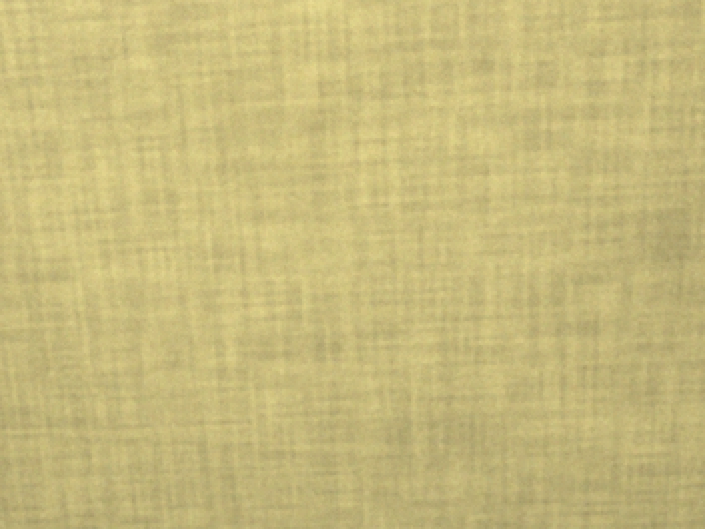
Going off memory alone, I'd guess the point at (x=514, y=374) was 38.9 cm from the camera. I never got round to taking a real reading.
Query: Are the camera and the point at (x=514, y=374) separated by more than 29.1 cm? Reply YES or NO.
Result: NO
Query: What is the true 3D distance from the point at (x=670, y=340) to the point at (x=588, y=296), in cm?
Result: 2.1 cm
